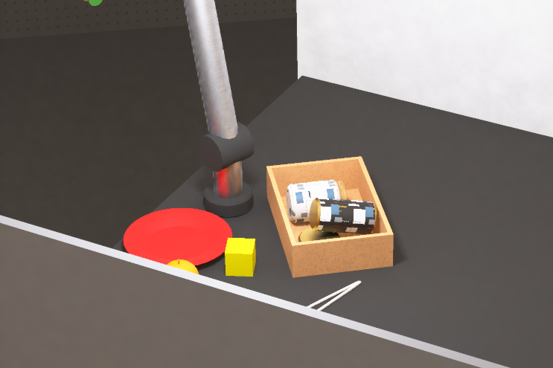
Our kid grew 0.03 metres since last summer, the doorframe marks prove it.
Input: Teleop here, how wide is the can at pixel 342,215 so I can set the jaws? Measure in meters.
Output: Roughly 0.06 metres.
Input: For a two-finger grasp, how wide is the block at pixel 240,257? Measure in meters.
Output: Roughly 0.06 metres.
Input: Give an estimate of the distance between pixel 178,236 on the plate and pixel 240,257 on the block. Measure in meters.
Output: Roughly 0.19 metres.
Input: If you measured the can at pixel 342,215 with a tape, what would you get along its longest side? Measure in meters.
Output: Roughly 0.13 metres.
